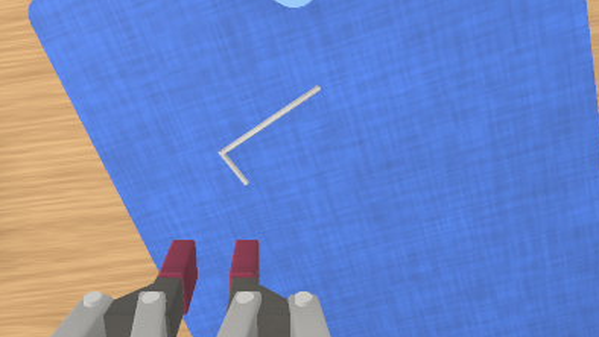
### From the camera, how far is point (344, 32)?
Roughly 0.255 m.

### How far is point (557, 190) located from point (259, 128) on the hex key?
Roughly 0.171 m.

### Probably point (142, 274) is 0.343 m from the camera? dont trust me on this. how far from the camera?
Roughly 0.32 m.

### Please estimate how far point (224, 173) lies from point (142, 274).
Roughly 0.089 m.

